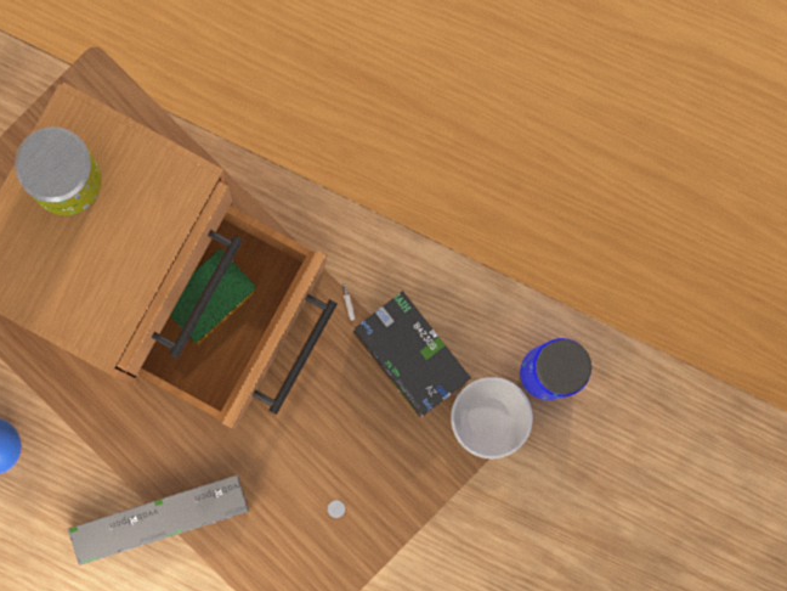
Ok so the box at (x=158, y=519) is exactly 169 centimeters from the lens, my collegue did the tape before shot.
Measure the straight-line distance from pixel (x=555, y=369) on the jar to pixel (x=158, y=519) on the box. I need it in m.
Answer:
~0.38 m
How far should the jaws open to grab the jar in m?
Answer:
~0.05 m
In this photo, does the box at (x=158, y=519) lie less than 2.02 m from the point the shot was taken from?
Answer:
Yes
